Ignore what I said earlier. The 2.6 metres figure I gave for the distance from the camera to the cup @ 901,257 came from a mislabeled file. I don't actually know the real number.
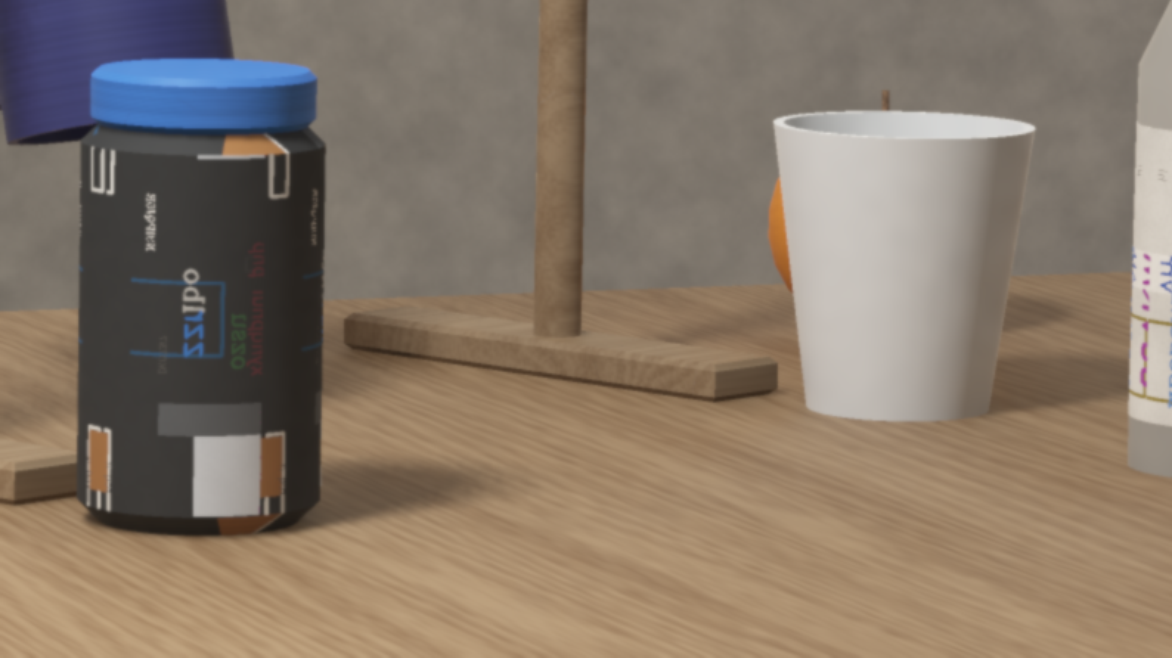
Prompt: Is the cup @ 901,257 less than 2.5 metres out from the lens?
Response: yep

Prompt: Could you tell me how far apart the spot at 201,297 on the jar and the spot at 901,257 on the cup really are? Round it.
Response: approx. 0.3 metres

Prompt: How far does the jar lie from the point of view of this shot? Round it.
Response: approx. 1.7 metres

